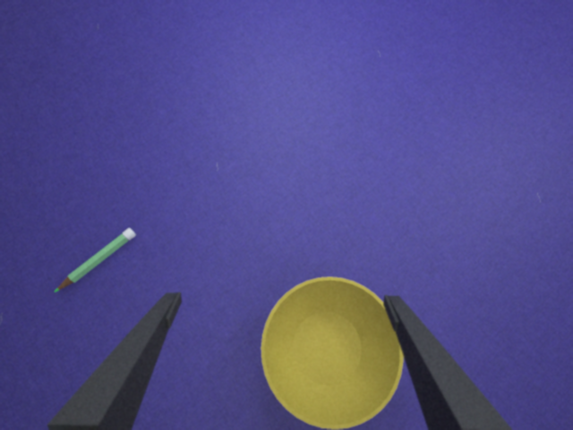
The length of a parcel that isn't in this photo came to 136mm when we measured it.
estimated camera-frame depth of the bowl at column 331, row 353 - 348mm.
